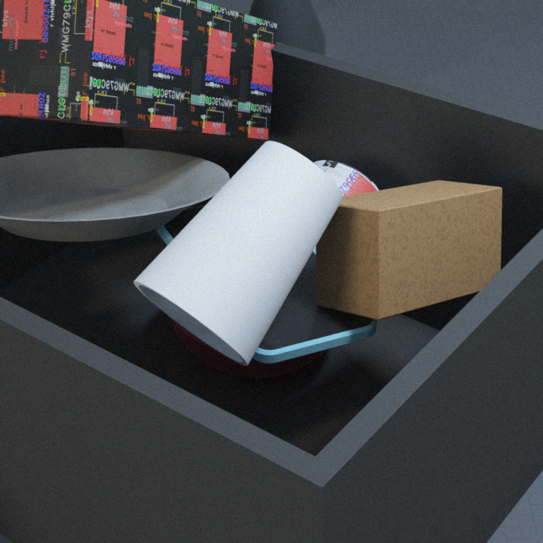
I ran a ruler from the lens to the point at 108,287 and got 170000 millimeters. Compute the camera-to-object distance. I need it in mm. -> 170000 millimeters can't be right. It looks like about 819 millimeters.
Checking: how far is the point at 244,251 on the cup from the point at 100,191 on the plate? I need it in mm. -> My estimate is 200 millimeters.
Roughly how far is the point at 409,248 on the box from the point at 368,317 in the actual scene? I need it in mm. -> Straight line: 44 millimeters.
